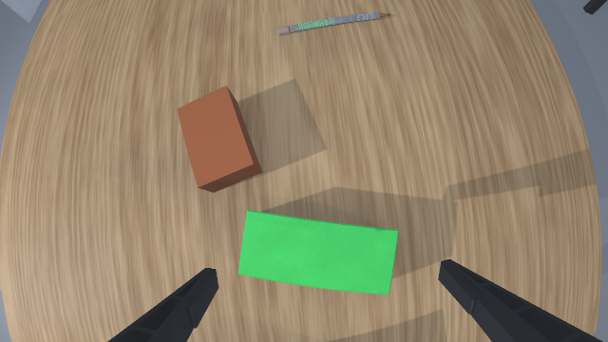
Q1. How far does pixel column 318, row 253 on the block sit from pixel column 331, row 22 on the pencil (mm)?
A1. I'd say 185 millimetres.

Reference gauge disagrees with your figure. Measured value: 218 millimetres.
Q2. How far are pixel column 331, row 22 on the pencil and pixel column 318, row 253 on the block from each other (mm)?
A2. It comes to 218 millimetres.

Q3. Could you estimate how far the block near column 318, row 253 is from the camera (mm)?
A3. The camera is 179 millimetres from the block near column 318, row 253.

